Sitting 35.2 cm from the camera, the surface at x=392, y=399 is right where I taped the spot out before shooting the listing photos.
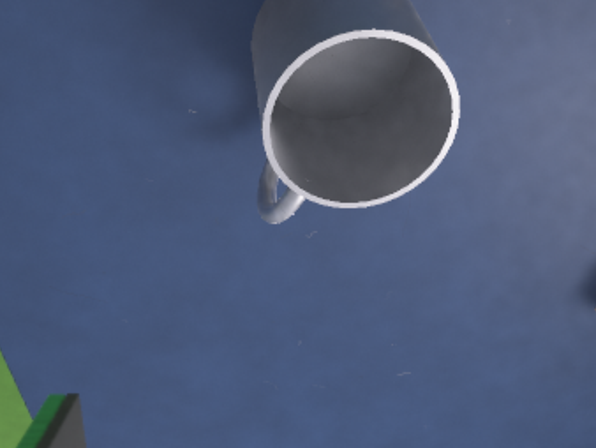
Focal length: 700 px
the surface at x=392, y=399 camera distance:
35.2 cm
